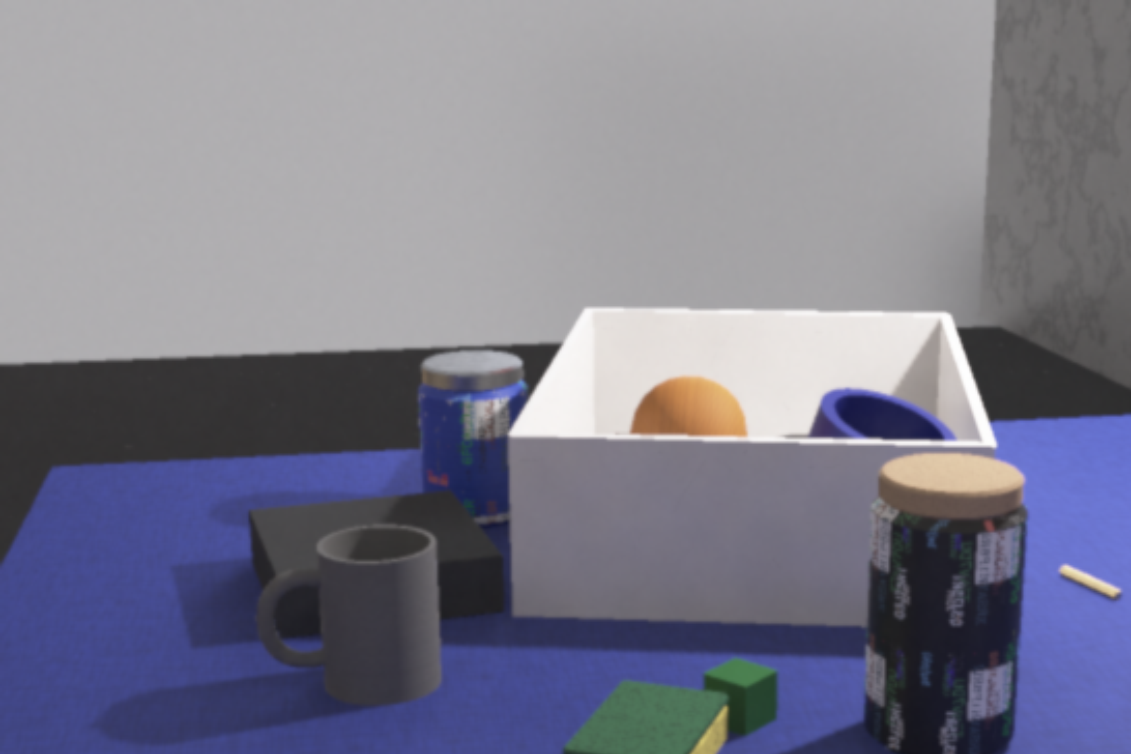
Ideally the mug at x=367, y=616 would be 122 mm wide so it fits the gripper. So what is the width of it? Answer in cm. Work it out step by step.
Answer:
Distance from the camera ≈ 101.7 cm
Edge pixels: (257, 620), (437, 613)
Size in the image = √((437 − 257)² + (620 − 613)²) = 180 px
Focal length ≈ 1800 px
True size = distance from the camera × size in the image / focal length = 101.7 × 180 / 1800 = 10.2 cm
